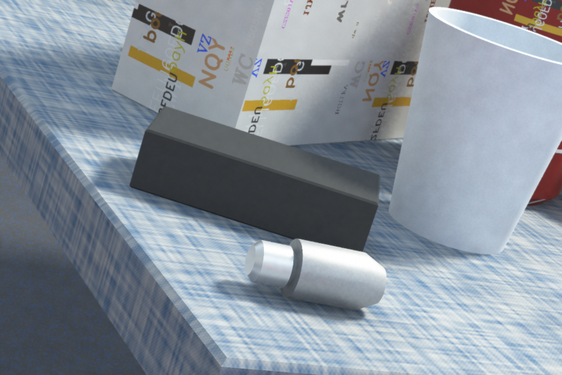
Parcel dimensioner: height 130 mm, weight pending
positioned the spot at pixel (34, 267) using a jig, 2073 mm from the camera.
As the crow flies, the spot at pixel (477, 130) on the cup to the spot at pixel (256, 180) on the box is 93 mm.
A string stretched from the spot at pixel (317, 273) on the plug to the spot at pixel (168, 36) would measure 197 mm.
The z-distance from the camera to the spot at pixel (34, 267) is 2073 mm.
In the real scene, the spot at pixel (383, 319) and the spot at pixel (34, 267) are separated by 1651 mm, point to point.
